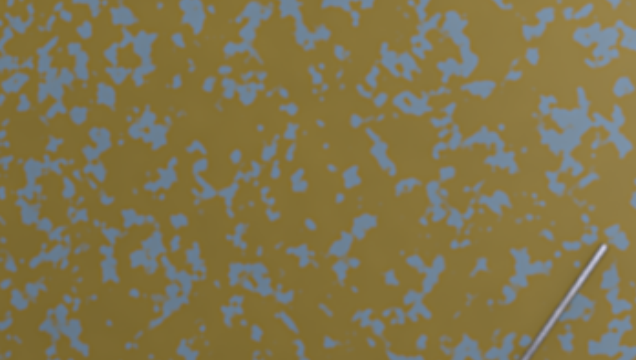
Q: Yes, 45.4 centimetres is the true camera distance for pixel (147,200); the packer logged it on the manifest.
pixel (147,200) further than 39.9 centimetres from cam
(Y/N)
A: Y
